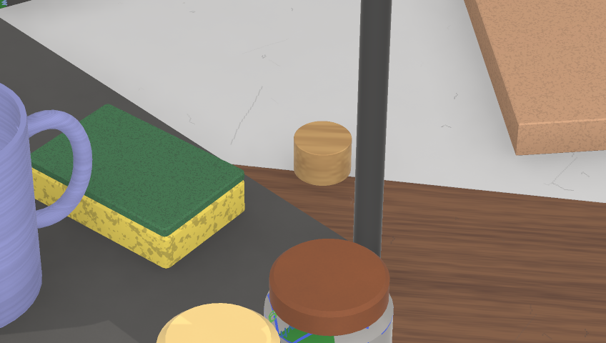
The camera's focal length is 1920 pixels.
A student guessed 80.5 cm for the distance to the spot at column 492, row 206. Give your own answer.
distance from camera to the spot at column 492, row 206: 110.6 cm.
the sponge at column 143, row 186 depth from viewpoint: 104.3 cm.
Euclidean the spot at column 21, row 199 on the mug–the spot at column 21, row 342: 7.6 cm.
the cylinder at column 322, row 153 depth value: 110.6 cm.
